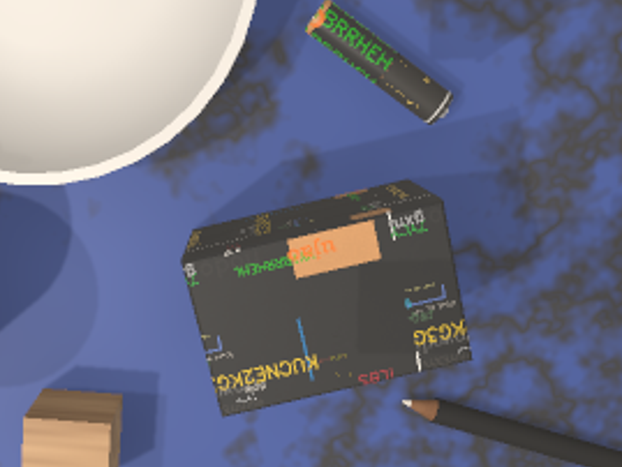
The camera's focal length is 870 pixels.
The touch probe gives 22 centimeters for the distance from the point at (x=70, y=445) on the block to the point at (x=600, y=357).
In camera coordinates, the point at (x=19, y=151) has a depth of 30.9 centimeters.
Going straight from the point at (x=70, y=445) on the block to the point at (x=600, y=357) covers 22 centimeters.
